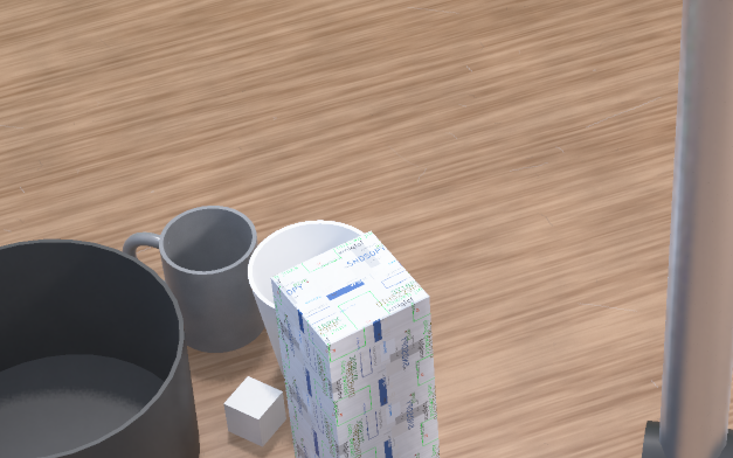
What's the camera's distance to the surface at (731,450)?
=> 1.38 m
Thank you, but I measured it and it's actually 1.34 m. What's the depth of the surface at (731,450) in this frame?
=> 1.34 m
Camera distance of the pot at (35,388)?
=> 1.6 m
